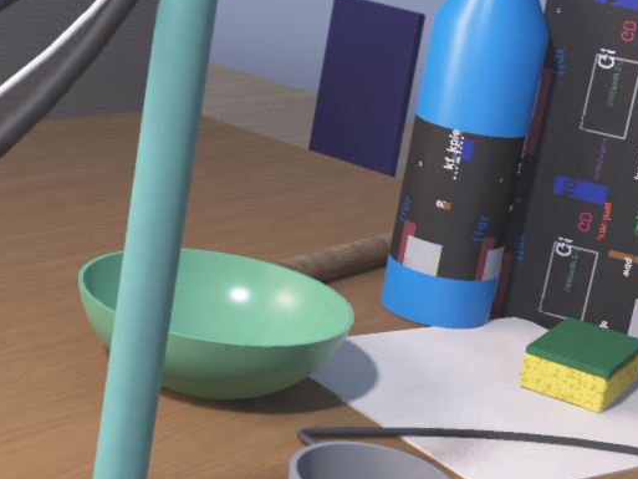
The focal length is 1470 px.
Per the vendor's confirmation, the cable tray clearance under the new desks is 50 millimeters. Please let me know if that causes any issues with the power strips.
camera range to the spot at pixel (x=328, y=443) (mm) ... 666
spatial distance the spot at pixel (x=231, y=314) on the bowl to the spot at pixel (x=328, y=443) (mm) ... 384
